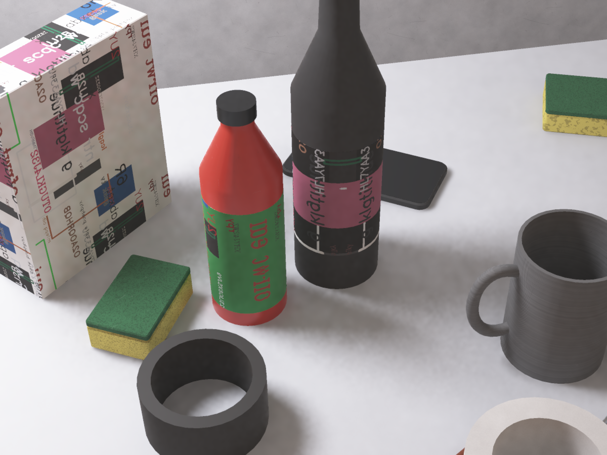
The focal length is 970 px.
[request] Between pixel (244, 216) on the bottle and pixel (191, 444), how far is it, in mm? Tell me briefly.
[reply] About 176 mm.
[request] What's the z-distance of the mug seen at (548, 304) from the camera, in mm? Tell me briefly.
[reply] Depth: 727 mm.
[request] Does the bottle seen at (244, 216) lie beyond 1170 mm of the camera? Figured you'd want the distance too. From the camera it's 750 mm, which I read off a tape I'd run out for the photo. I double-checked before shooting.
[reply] No.
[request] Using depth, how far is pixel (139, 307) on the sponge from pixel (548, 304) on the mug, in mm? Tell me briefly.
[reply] 328 mm
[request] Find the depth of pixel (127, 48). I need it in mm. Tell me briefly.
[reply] 820 mm.
